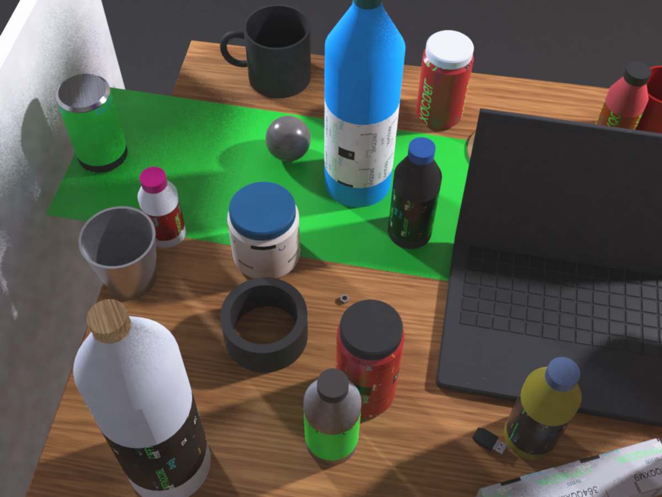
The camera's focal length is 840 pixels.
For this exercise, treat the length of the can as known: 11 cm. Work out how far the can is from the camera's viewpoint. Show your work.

True size: about 11.0 cm (your figure)
Edges: (76, 75), (108, 170)
Apparent size = sqrt((108 - 76)^2 + (170 - 75)^2) = 100 px
Depth = focal length * true size / apparent size = 840 * 11.0 / 100 = 92.4 cm
